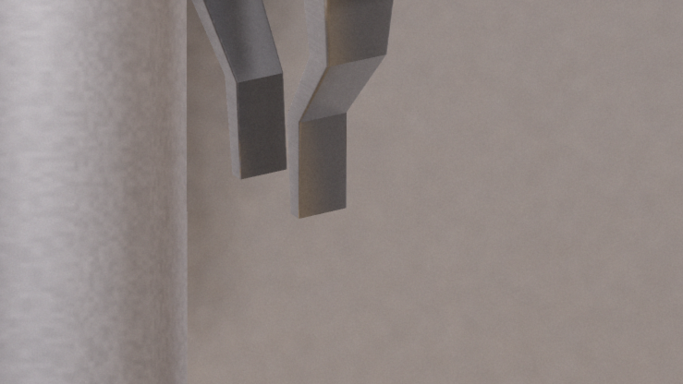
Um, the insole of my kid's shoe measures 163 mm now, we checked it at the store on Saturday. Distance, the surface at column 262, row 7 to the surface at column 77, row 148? Somewhere around 536 mm.
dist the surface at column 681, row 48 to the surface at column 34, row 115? That's roughly 616 mm.
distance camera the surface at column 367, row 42 Roughly 1140 mm from the viewpoint.
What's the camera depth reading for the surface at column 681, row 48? Looks like 1262 mm.
